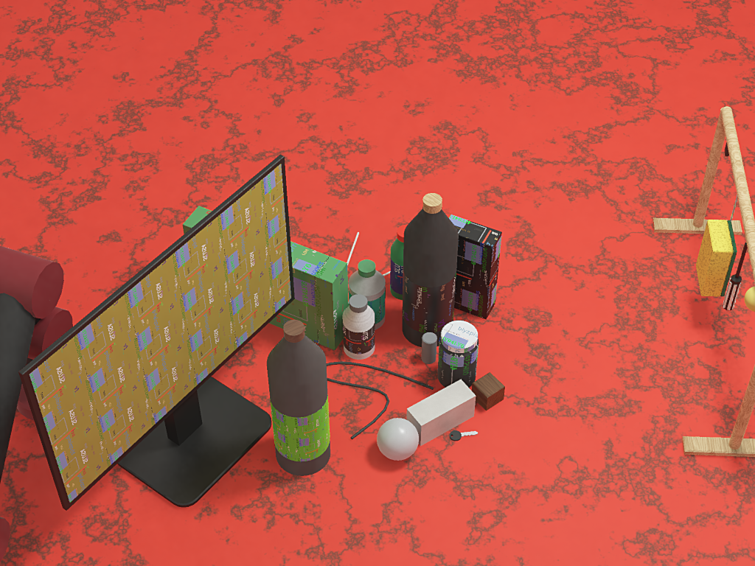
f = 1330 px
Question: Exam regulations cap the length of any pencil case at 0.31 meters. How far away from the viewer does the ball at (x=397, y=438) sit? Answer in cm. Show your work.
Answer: True size ≈ 6.5 cm
Opposite edges: (383, 424), (412, 453)
Size in the image = √((412 − 383)² + (453 − 424)²) = 41 px
Depth = focal length × true size / size in the image = 1330 × 6.5 / 41 = 210.9 cm
